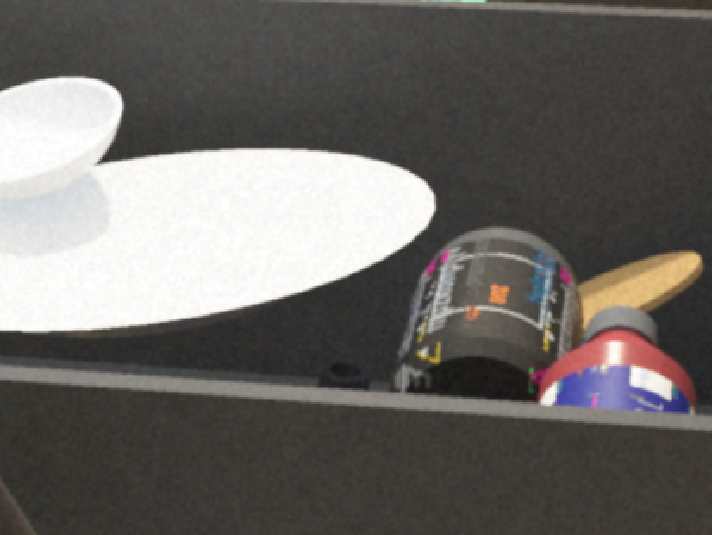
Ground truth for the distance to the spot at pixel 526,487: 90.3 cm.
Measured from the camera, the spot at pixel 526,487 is 90.3 cm away.
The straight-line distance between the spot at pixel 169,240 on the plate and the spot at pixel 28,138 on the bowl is 13.5 cm.
